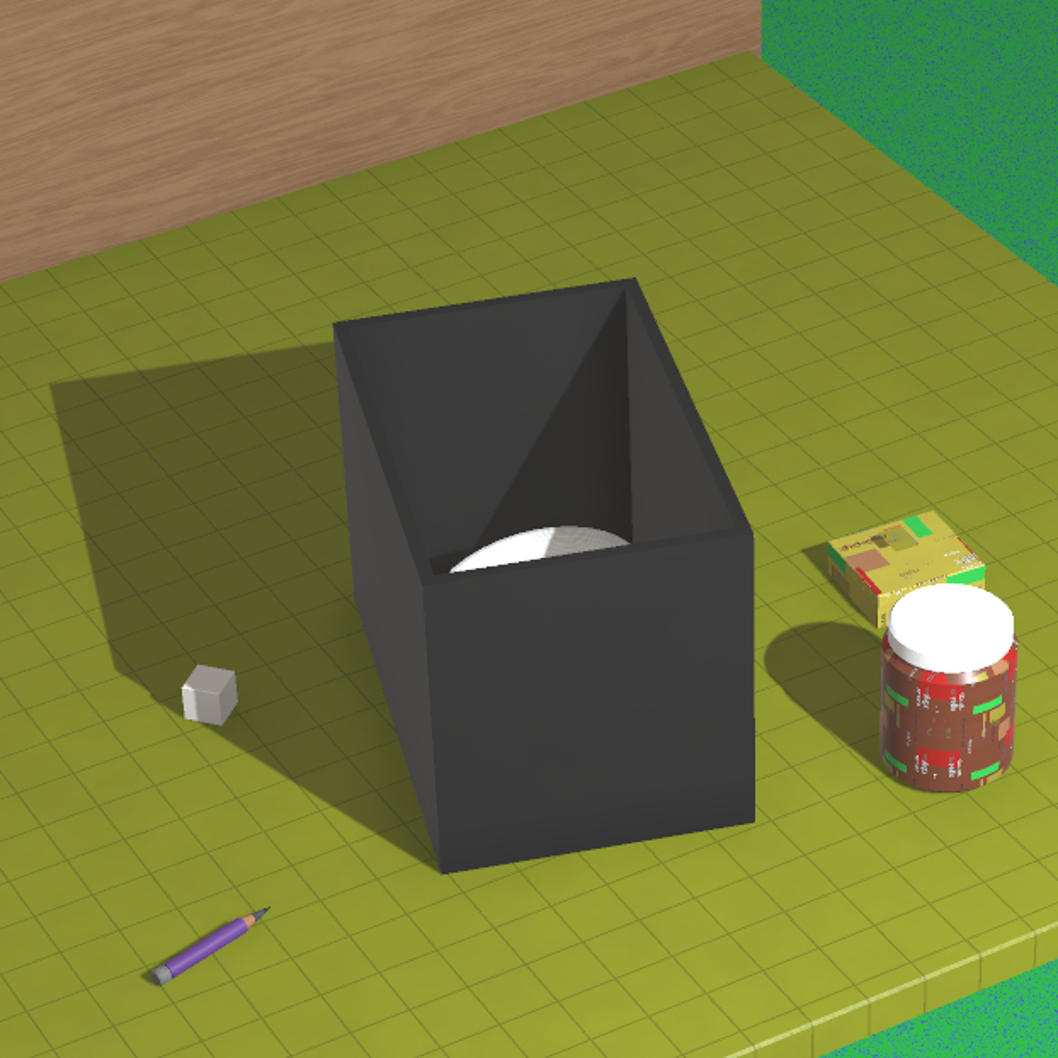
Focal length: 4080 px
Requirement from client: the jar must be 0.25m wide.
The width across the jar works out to 0.08m.
